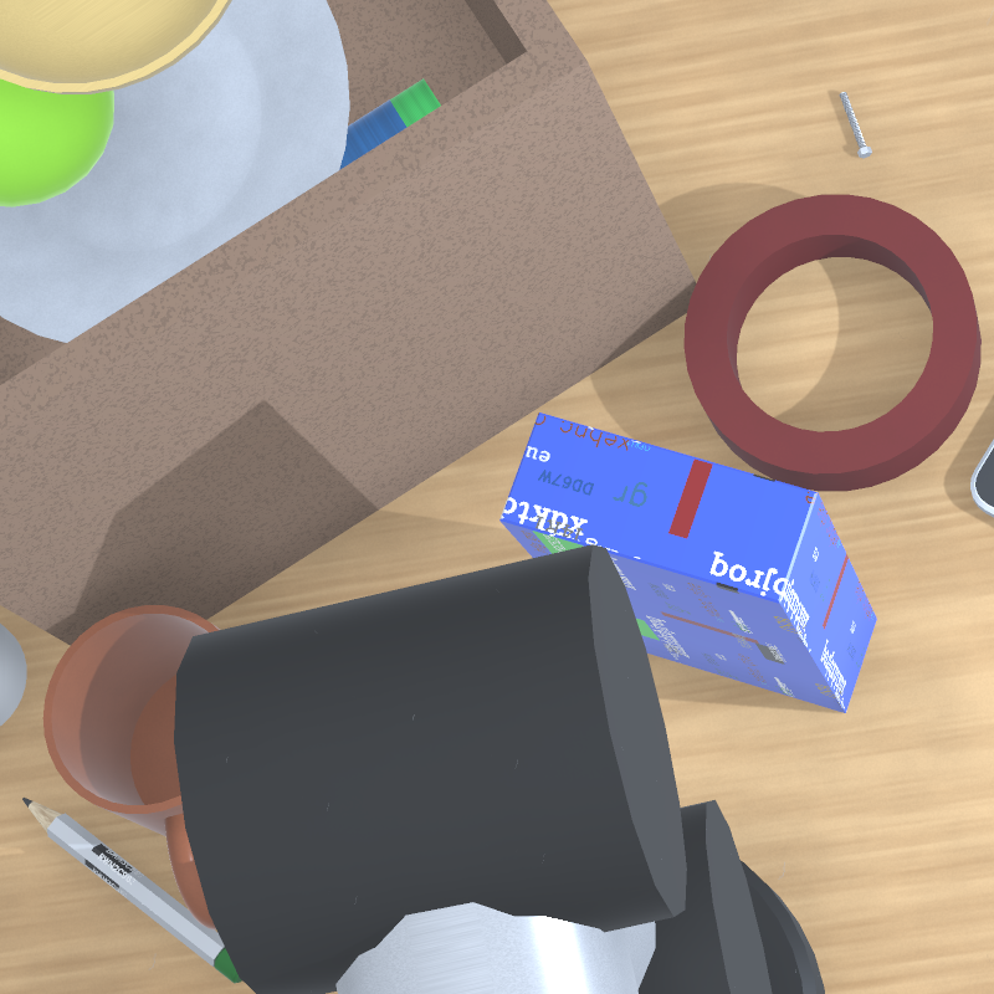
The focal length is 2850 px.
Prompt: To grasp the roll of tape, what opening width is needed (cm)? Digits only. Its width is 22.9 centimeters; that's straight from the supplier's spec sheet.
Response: 22.9

